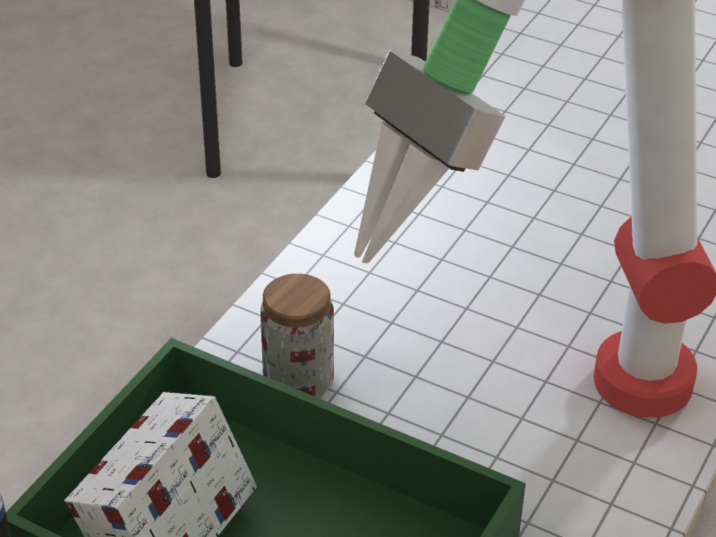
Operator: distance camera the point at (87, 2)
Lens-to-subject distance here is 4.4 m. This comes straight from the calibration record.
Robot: 4.4 m
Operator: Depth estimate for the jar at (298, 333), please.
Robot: 1.91 m
